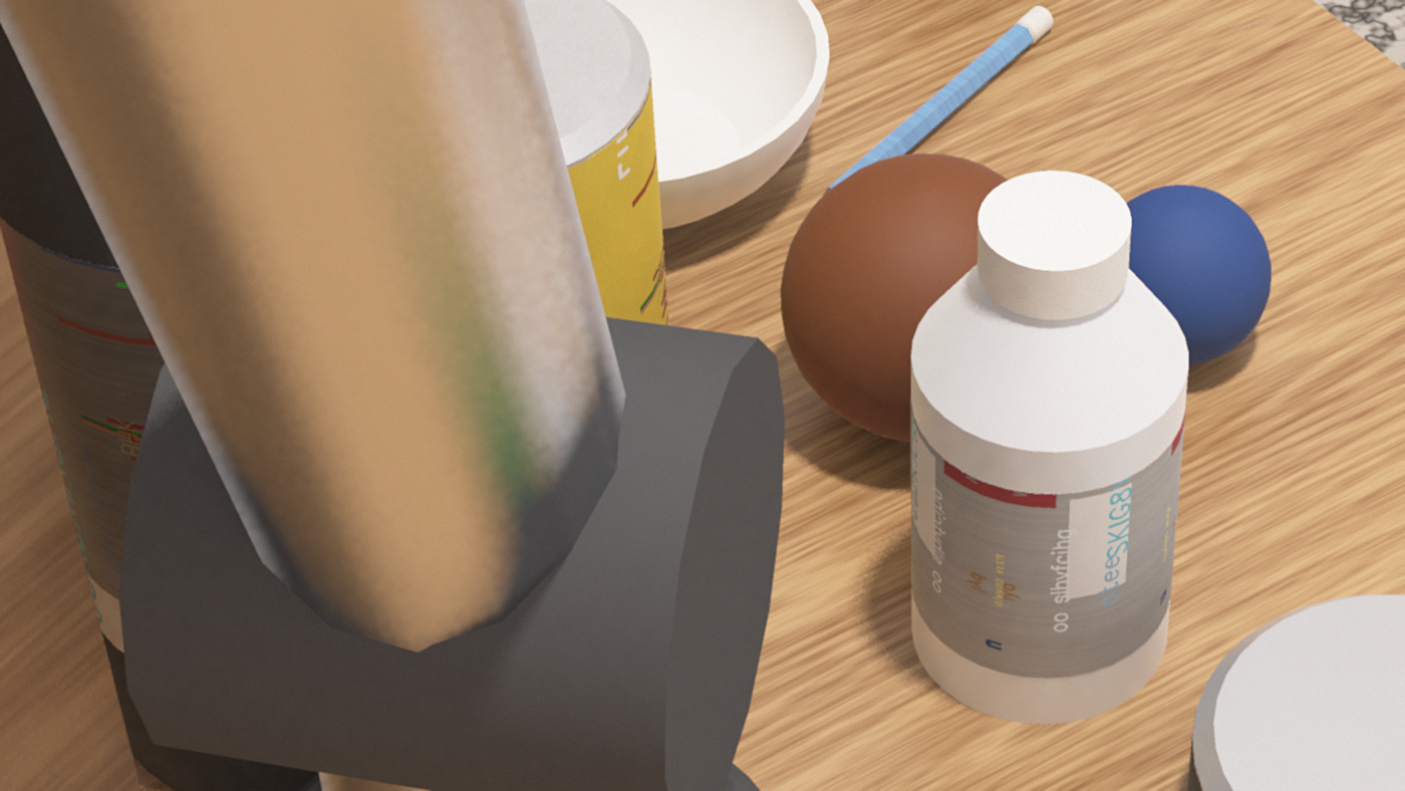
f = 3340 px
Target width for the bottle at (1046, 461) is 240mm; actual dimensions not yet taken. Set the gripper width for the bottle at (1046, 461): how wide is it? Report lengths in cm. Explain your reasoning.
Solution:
Distance from the camera ≈ 68.6 cm
Edge pixels: (911, 447), (1181, 447)
Span in the image = 1181 - 911 = 270 px
Physical span = distance from the camera · span in the image / focal length = 68.6 · 270 / 3340 = 5.5 cm
